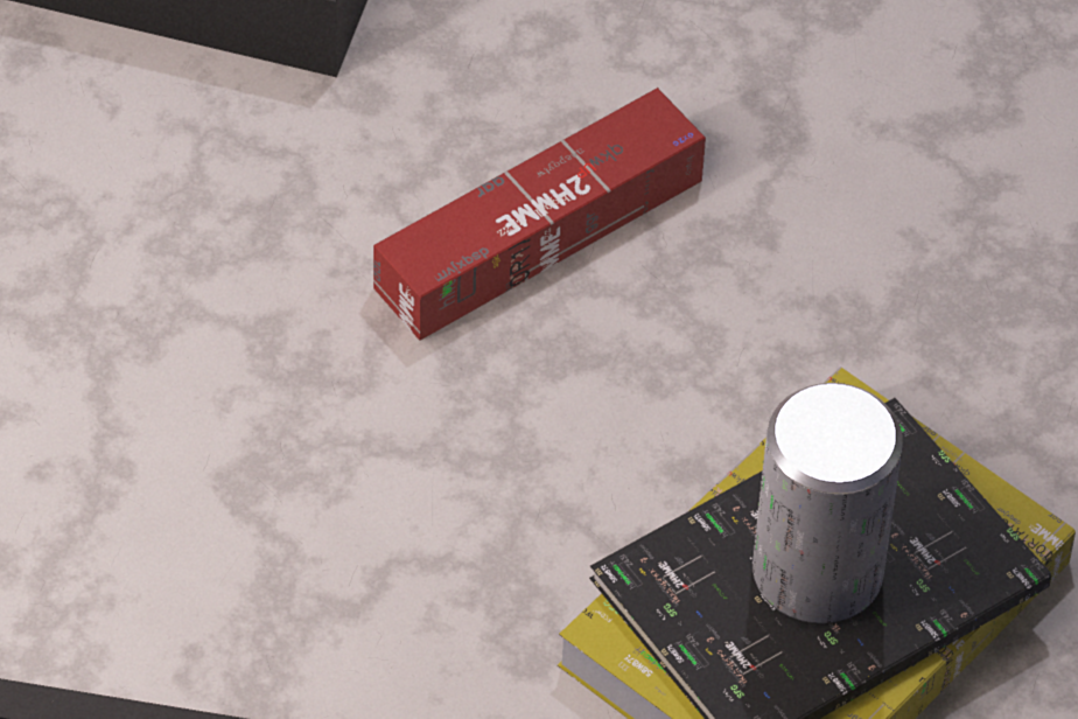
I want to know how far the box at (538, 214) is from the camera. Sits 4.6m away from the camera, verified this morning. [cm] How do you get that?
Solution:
Depth = 460.0 cm, as given
No estimate is needed, so the answer is 460.0 cm.
